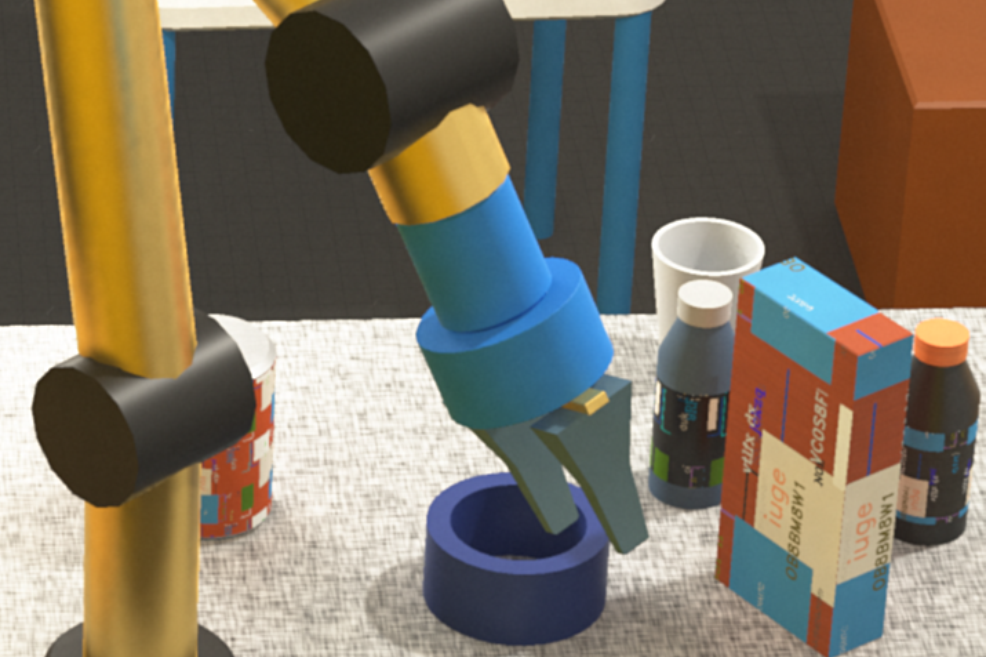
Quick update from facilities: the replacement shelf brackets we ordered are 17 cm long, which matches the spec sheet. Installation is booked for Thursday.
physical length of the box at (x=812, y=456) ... 21 cm
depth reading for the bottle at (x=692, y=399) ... 307 cm
